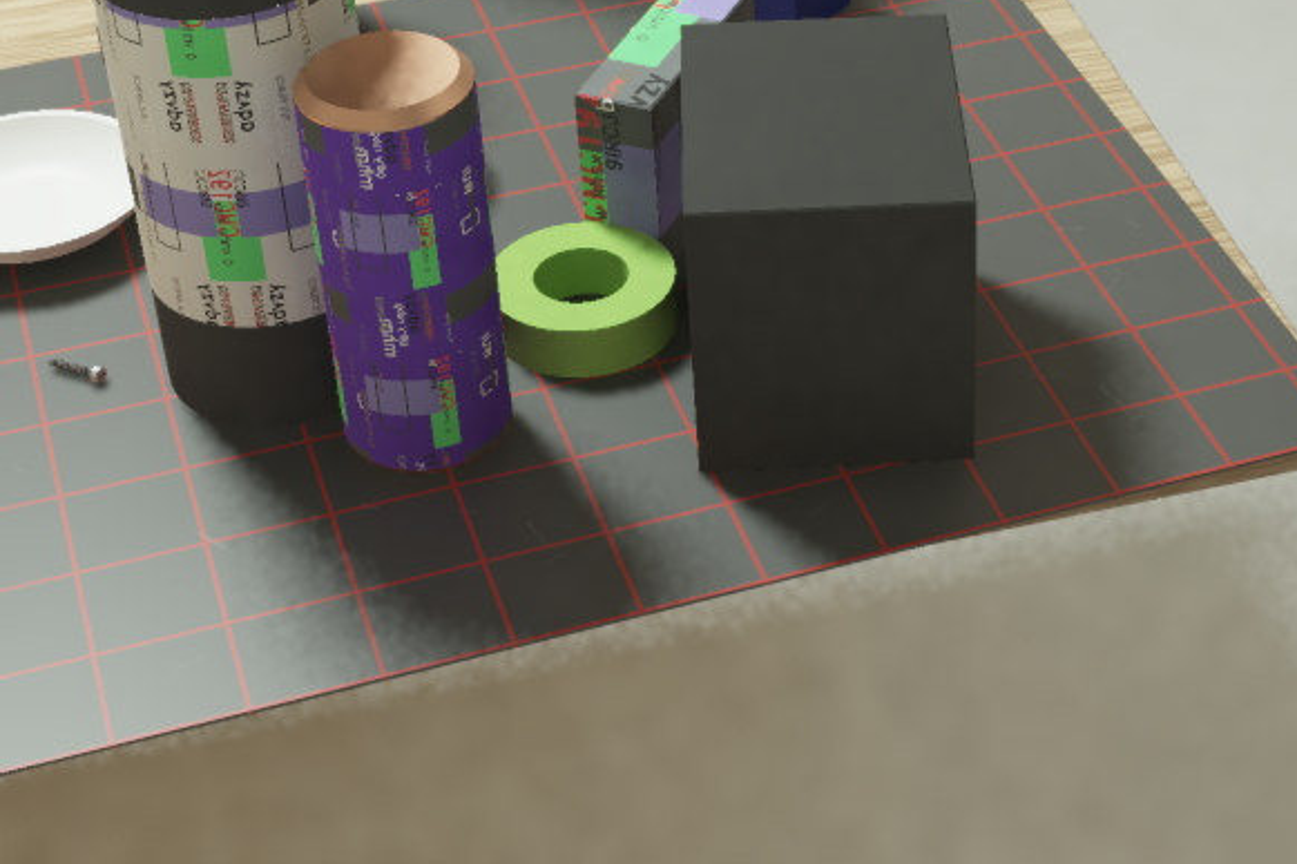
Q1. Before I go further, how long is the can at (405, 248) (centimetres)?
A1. 13.9 centimeters

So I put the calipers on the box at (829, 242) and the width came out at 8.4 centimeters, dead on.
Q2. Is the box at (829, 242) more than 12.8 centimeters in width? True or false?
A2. false

